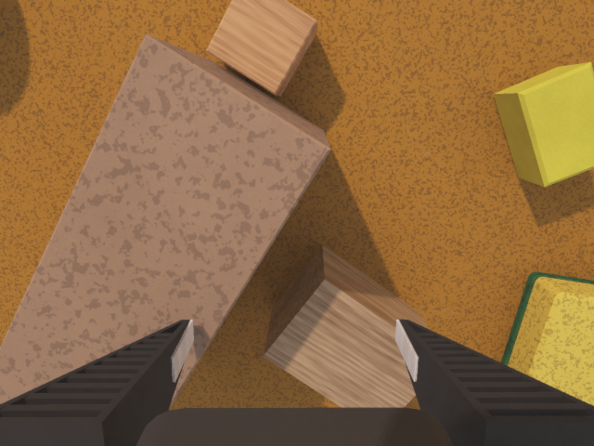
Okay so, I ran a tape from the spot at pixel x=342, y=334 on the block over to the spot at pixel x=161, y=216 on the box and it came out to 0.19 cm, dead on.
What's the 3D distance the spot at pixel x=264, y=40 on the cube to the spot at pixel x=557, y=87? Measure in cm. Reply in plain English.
11.9 cm or so.

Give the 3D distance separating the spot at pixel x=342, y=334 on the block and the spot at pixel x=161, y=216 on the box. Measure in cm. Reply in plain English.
0.19 cm can't be right. It looks like about 9.6 cm.

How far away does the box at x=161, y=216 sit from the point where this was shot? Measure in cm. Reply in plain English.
13.1 cm.

